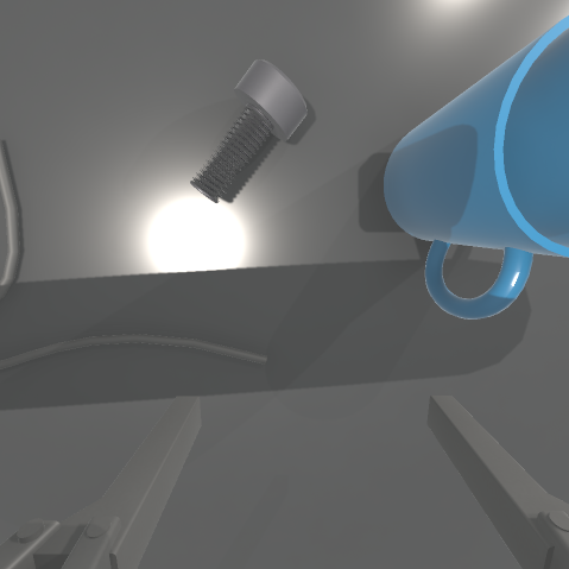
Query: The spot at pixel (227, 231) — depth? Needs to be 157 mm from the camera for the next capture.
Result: 207 mm
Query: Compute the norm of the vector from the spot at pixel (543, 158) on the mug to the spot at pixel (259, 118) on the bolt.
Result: 156 mm
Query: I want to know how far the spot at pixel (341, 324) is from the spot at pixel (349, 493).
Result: 146 mm
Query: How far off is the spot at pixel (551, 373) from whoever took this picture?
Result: 227 mm
